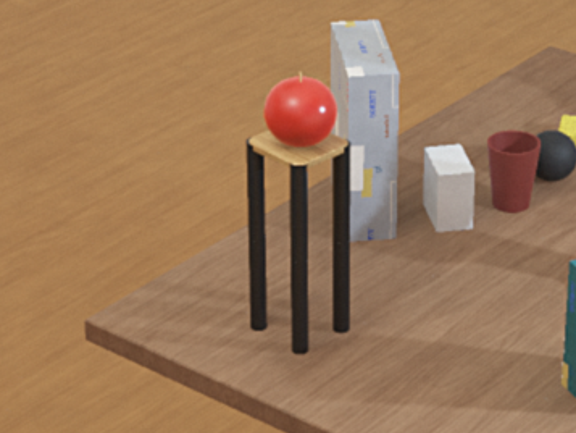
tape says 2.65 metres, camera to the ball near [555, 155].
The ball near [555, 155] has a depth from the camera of 2.65 metres.
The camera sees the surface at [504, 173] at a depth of 2.59 metres.
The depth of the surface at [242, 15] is 5.27 metres.
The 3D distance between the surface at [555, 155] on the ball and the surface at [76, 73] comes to 2.49 metres.
